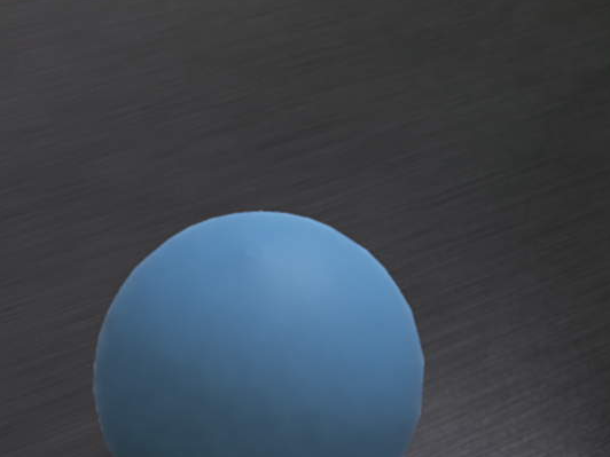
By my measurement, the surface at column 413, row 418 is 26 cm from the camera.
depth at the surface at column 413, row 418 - 26 cm
